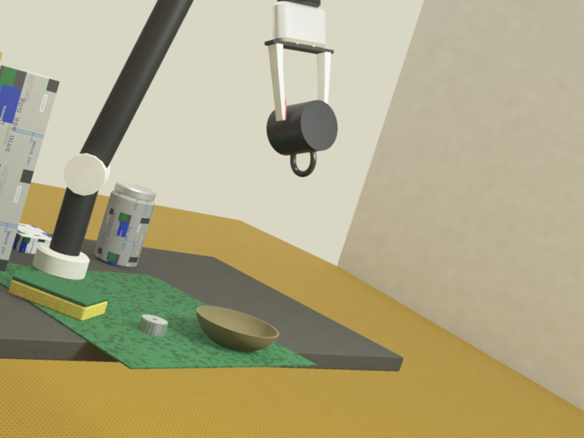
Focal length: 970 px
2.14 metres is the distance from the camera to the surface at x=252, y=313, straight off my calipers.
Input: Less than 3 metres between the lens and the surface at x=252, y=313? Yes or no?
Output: Yes.
